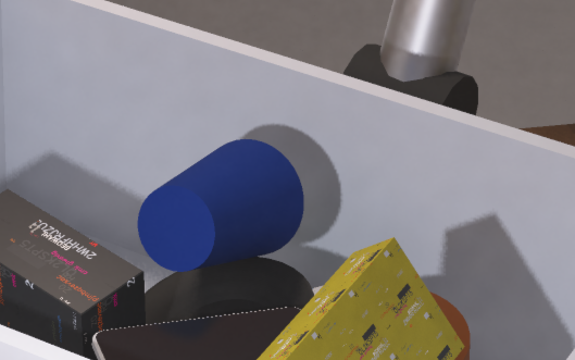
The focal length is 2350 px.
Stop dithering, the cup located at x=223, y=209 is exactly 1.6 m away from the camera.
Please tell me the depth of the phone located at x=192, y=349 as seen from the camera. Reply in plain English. 1.54 m.
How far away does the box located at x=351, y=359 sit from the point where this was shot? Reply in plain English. 1.49 m from the camera.
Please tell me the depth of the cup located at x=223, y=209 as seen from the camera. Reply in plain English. It's 1.6 m.
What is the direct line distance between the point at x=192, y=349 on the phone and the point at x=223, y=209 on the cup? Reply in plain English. I get 0.11 m.
